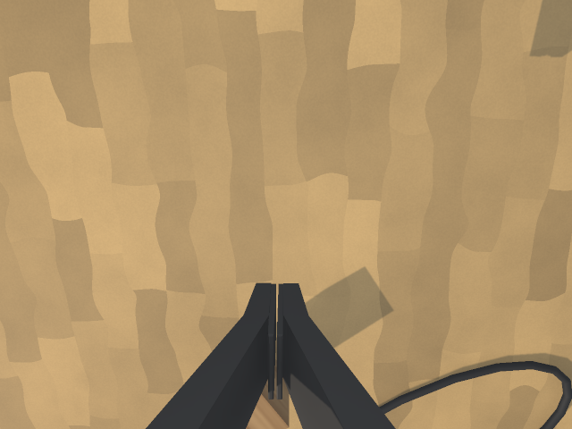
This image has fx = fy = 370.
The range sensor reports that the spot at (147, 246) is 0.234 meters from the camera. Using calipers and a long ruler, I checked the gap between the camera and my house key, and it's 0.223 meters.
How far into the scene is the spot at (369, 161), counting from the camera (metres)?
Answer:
0.216
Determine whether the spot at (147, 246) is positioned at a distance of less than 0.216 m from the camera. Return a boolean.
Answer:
False
